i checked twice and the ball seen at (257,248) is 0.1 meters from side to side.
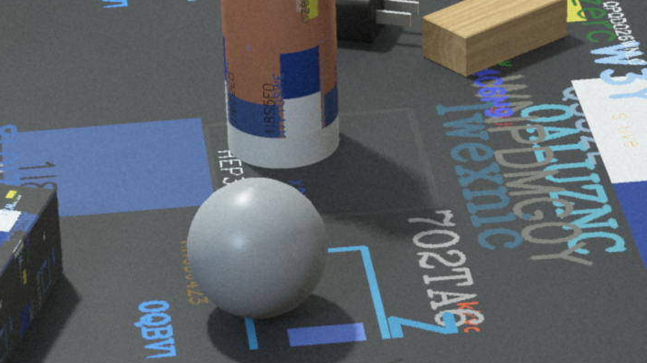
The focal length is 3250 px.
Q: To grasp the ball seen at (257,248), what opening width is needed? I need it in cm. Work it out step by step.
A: True size ~ 10.0 cm (your figure)
There's nothing to calculate: the width is 10.0 cm.
